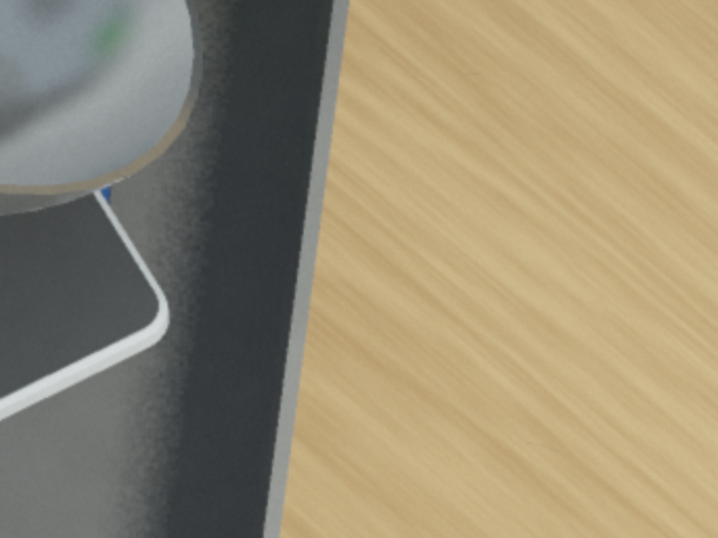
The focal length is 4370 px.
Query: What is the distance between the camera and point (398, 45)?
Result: 1.33 metres.
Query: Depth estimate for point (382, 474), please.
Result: 1.32 metres.
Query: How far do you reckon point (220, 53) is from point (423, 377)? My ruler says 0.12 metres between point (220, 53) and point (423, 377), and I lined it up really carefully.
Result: 0.12 metres.
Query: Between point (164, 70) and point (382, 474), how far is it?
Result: 0.18 metres.
